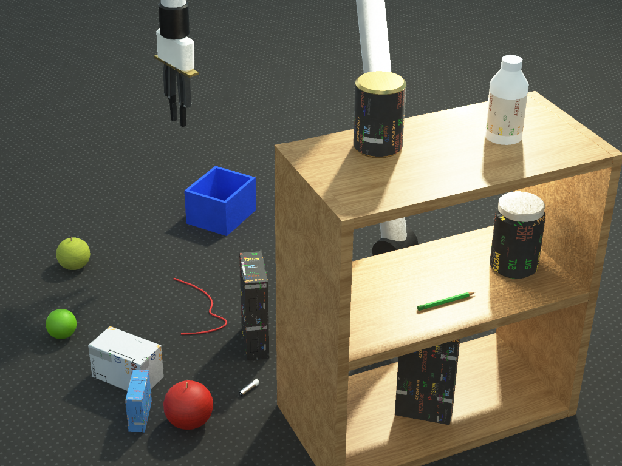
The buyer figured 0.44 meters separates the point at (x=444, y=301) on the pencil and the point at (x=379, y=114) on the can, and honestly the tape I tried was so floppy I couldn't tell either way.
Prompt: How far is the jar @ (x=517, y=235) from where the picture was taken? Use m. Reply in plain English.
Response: I'd estimate 1.78 meters.

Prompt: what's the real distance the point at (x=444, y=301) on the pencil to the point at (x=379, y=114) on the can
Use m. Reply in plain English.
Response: That's roughly 0.34 meters.

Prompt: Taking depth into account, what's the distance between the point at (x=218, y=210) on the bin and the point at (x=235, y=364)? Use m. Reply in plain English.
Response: About 0.45 meters apart.

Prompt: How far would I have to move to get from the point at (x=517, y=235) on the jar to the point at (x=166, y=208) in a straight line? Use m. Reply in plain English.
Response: roughly 0.98 meters

